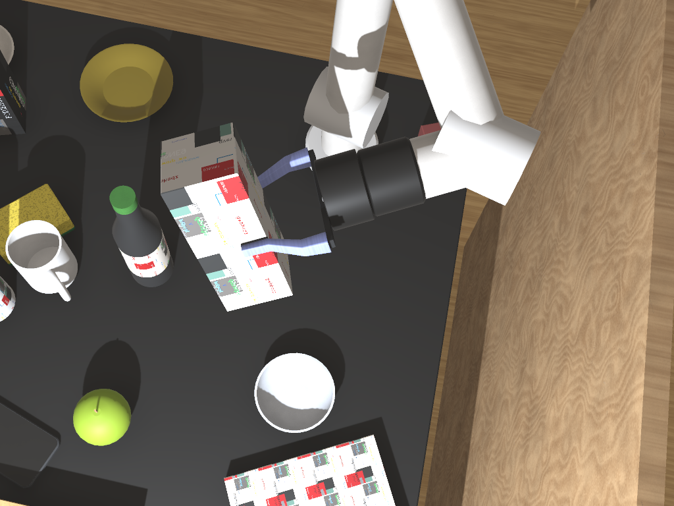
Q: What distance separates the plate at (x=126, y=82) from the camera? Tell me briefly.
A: Close to 1298 mm.
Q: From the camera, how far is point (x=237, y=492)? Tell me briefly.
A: 1062 mm or so.
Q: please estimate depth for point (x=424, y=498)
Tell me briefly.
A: Looks like 1704 mm.
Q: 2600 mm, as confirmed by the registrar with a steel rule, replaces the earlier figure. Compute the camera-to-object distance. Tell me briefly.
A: The depth is 2600 mm.
